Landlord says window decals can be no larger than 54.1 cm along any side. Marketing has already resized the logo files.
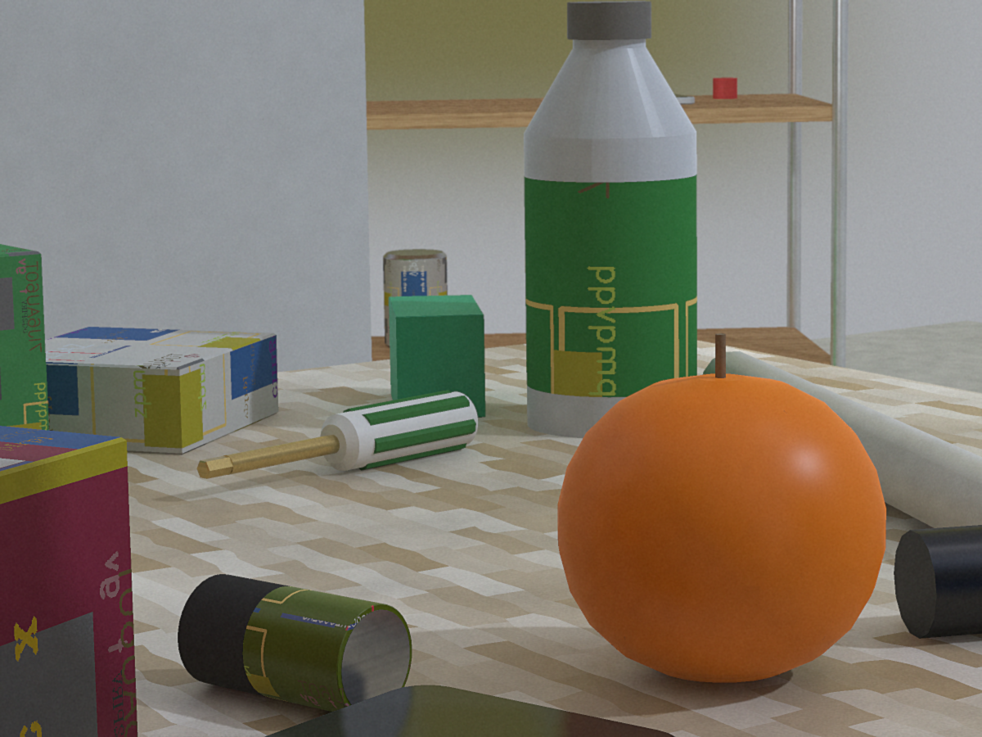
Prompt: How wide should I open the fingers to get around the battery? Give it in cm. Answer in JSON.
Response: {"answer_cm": 2.6}

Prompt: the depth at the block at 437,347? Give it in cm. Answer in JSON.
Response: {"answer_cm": 94}

